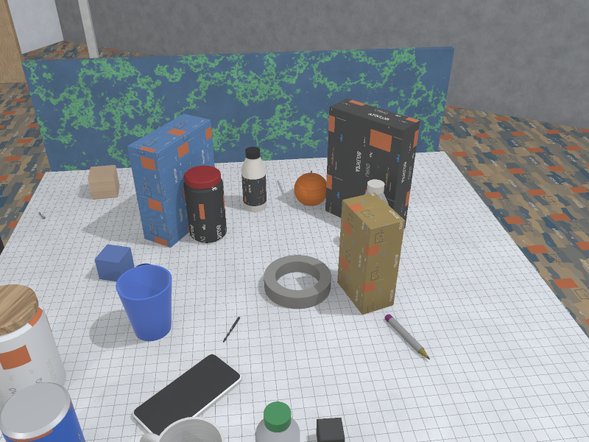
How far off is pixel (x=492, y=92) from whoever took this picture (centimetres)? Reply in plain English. 310.6 cm or so.
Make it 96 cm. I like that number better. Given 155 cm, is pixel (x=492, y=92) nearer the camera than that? No
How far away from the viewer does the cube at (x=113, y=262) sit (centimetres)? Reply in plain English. Looks like 92 cm.
